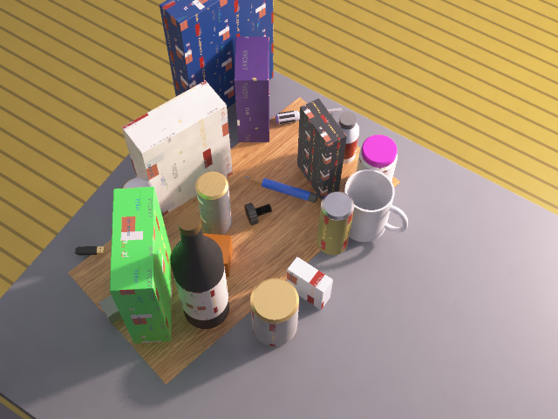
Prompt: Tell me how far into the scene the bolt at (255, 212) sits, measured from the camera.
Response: 1.323 m

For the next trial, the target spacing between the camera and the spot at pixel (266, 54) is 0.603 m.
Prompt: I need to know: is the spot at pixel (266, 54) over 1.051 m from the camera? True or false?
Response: True

